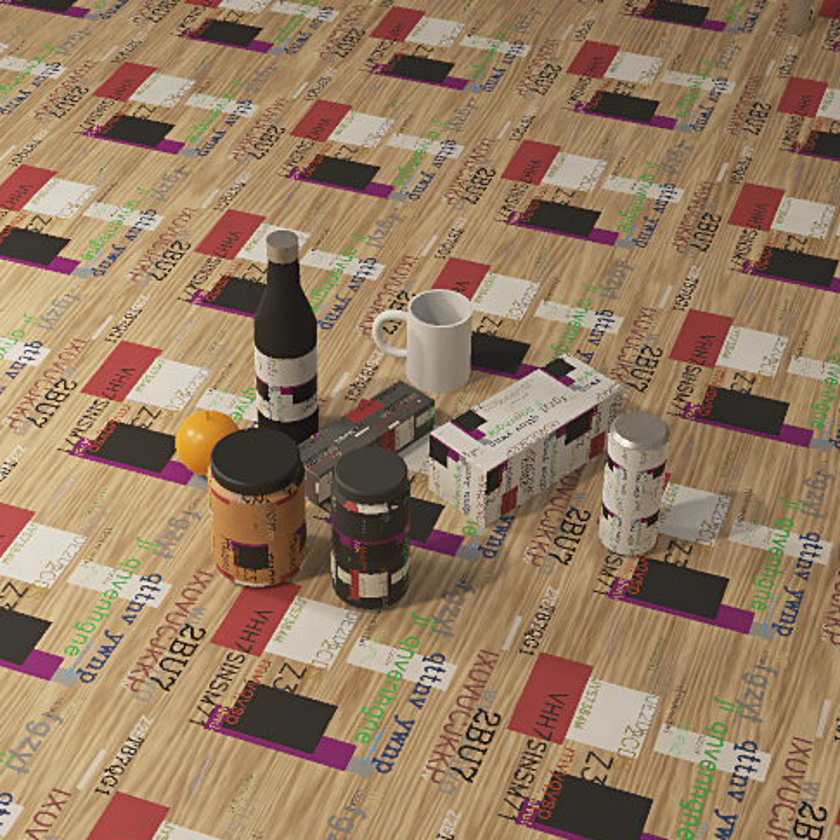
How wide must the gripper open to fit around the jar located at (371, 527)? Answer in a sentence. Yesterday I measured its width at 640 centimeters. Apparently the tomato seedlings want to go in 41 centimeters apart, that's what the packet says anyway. About 7 centimeters, going by the photo. Is 640 centimeters a typo?
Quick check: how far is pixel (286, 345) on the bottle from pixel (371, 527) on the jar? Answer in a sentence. I'd say 24 centimeters.
